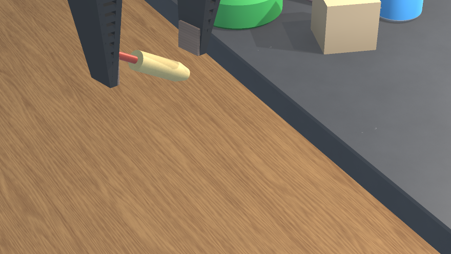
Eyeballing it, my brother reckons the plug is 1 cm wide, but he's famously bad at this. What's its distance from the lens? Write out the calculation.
Actual span ~ 1.0 cm
Endpoints: (151, 74), (156, 55)
Span in pixels = sqrt((156 - 151)**2 + (74 - 55)**2) = 20 px
Focal length ~ 960 px
Depth = focal length * actual span / span in pixels = 960 * 1.0 / 20 = 48.0 cm
